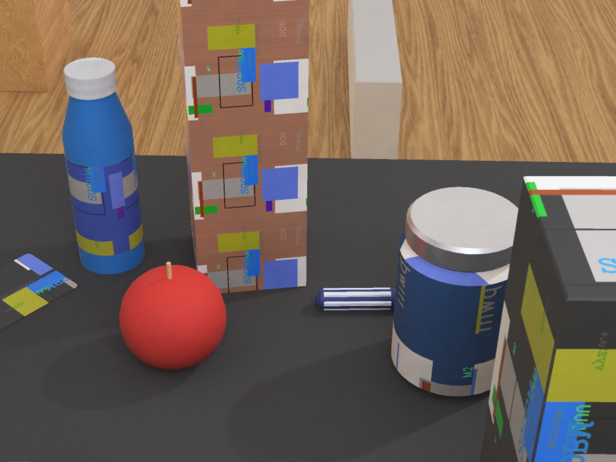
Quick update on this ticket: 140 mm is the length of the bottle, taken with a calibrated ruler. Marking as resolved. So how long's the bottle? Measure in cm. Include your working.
Actual span ≈ 14.0 cm (your figure)
So the length is 14.0 cm.
